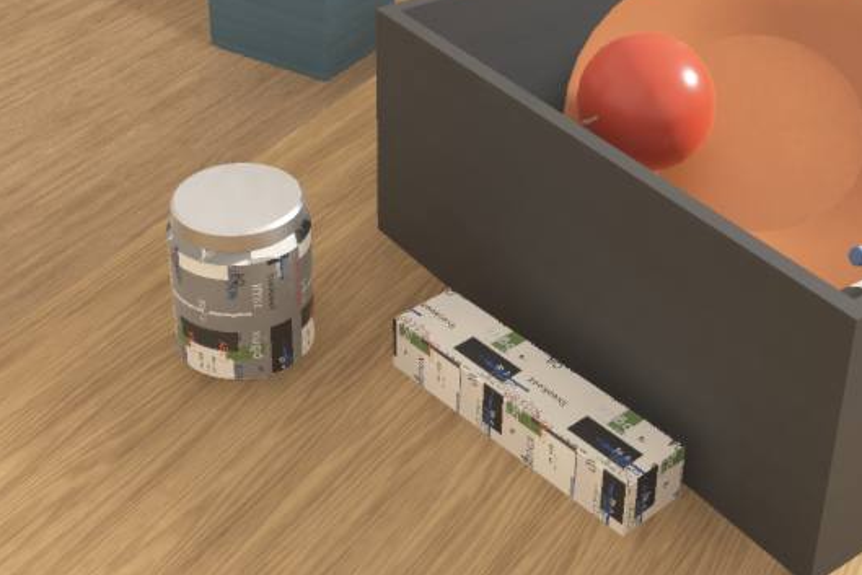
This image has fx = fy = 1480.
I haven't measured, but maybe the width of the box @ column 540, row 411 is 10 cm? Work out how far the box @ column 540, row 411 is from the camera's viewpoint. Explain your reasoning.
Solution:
Actual size ≈ 5.6 cm
Edges: (505, 448), (565, 367)
Apparent size = √((565 - 505)² + (448 - 367)²) = 101 px
Depth = focal length × actual size / apparent size = 1480 × 5.6 / 101 = 82.1 cm
